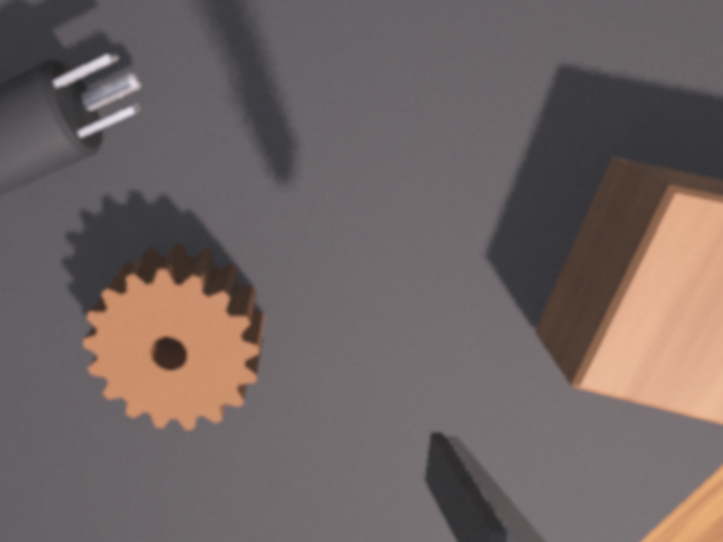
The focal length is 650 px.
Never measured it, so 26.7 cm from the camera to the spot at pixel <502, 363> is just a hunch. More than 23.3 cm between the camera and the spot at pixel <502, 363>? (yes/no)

No.

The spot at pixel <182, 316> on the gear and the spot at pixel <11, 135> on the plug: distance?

I get 6.2 cm.

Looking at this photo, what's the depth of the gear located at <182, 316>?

Roughly 16 cm from the viewpoint.

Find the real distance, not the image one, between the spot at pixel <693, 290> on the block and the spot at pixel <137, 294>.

Roughly 12.2 cm.

